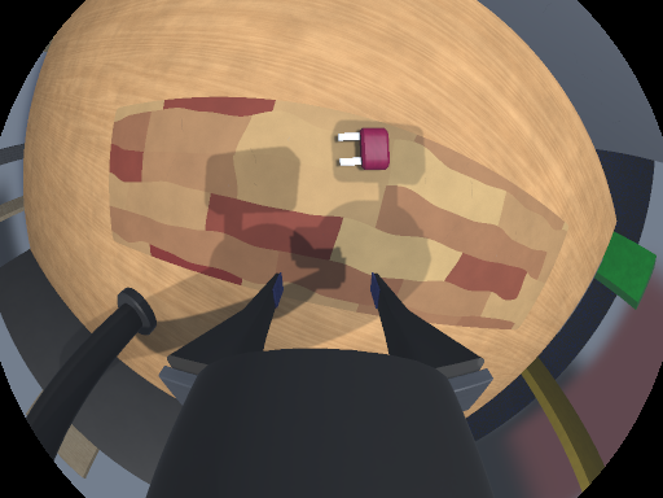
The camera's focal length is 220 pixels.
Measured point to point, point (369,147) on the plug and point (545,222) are 10.8 in apart.
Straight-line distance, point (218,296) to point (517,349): 21.2 in.
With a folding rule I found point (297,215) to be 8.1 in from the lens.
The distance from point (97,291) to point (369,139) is 22.4 in.
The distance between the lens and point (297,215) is 8.1 in.
